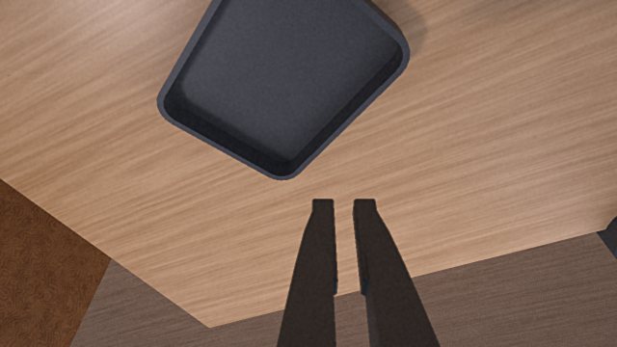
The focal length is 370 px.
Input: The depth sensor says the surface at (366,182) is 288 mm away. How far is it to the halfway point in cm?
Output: That comes to 14.4 cm.
